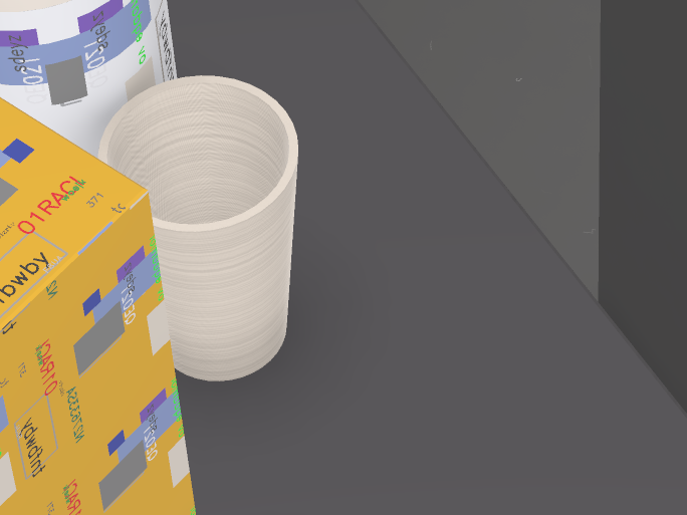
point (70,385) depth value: 97.6 centimetres
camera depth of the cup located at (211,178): 127.5 centimetres
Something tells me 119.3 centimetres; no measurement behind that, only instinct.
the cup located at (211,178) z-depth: 127.5 centimetres
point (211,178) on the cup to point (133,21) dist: 7.8 centimetres
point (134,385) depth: 100.5 centimetres
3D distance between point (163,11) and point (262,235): 8.7 centimetres
